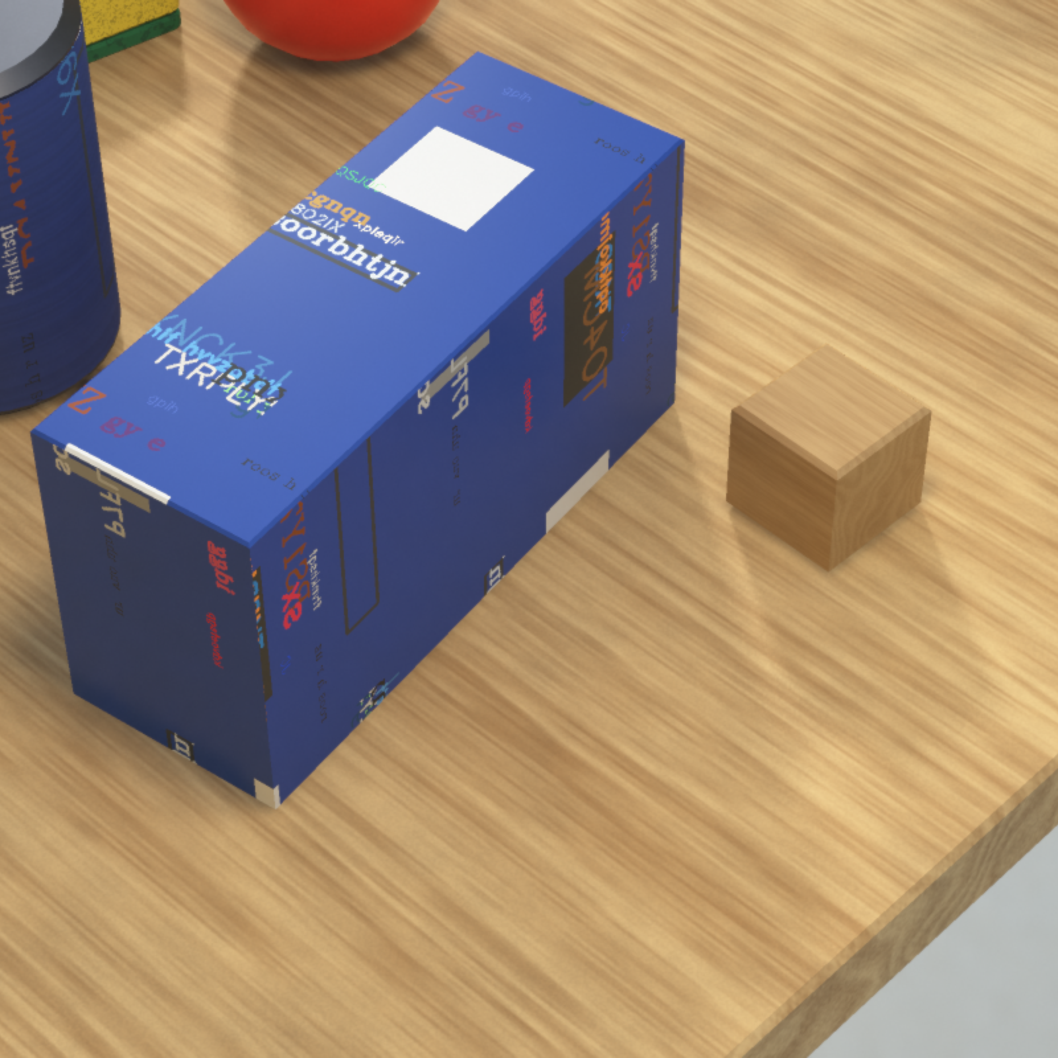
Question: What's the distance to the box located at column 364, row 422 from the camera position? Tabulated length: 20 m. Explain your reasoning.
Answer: 20 m can't be right, so I'll go by the picture.
Physical size ≈ 19.9 cm
Edges: (79, 696), (642, 122)
Apparent size = √((642 − 79)² + (696 − 122)²) = 804 px
Focal length ≈ 3110 px
Depth = focal length × physical size / apparent size = 3110 × 19.9 / 804 = 77.0 cm
